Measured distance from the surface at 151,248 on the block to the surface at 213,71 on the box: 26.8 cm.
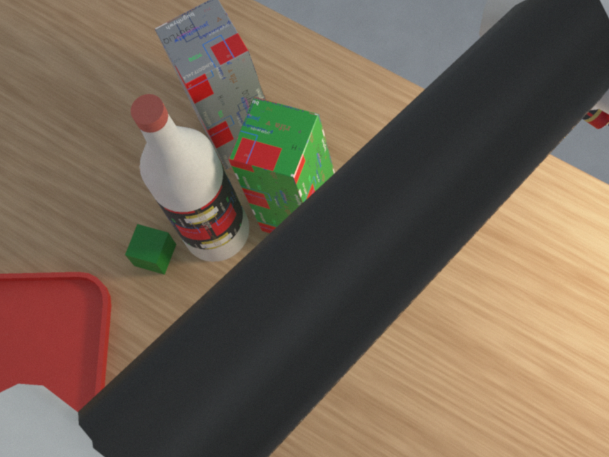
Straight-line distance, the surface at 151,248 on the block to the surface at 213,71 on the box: 26.8 cm.
